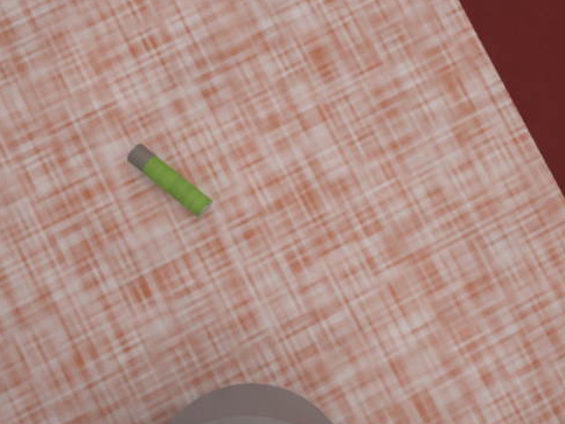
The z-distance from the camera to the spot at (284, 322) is 239 mm.
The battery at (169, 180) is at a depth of 233 mm.
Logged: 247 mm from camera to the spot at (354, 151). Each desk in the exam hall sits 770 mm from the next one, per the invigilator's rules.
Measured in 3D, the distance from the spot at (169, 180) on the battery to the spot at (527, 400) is 201 mm.
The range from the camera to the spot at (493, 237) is 245 mm.
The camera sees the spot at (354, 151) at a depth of 247 mm.
